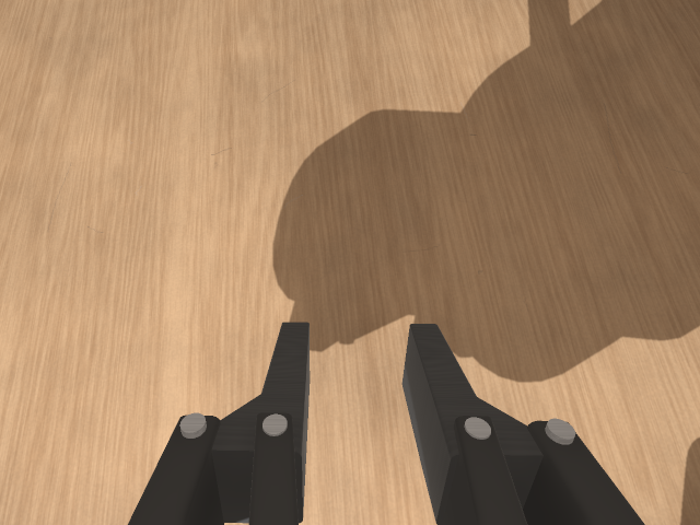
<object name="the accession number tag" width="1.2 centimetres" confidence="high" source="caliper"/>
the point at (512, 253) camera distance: 13.8 centimetres
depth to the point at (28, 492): 11.1 centimetres
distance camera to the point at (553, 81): 16.4 centimetres
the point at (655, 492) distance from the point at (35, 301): 19.9 centimetres
